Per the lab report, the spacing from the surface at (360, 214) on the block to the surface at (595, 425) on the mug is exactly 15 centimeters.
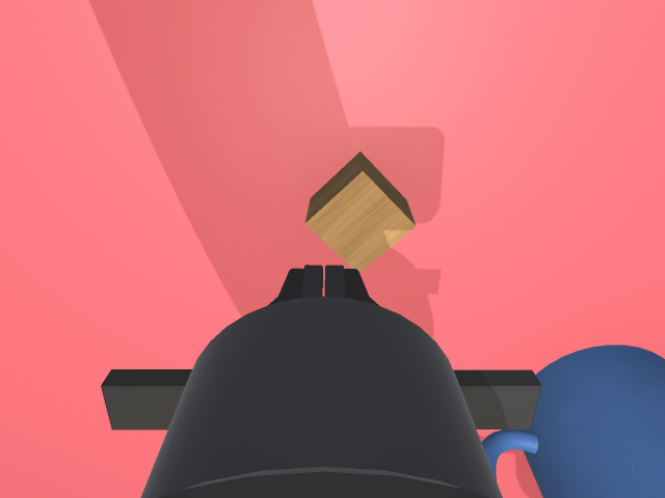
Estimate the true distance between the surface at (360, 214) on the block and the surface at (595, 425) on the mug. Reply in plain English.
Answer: According to the information above, 15 centimeters.
